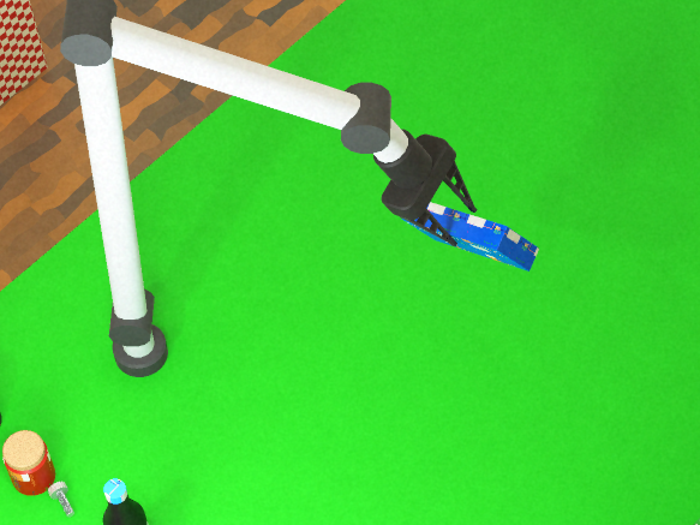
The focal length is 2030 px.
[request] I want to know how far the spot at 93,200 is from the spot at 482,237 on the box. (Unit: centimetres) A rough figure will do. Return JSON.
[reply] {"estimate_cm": 162}
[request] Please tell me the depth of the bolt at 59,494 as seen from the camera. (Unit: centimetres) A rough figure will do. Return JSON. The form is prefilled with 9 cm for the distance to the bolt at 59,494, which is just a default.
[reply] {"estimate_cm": 300}
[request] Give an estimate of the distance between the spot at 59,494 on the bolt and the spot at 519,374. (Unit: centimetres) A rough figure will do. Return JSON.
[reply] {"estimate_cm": 72}
